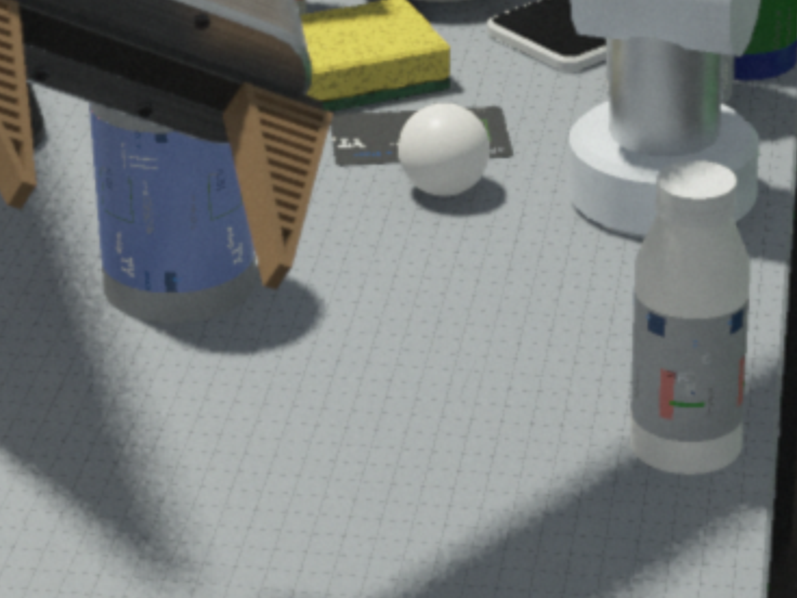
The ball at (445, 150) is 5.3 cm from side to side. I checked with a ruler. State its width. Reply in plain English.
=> No need to estimate: it's 5.3 cm.
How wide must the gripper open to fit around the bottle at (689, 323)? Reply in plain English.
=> 5.7 cm wide.
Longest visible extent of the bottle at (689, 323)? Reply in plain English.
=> 16.3 cm end to end.
